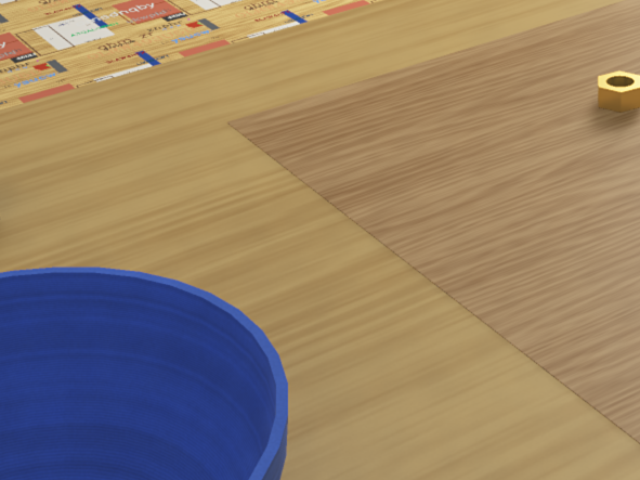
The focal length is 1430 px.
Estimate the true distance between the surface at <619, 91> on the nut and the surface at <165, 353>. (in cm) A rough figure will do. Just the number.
28

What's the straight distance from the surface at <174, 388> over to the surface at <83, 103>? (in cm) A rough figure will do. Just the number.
29

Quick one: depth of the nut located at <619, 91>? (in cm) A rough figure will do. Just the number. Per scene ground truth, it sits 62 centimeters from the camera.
62

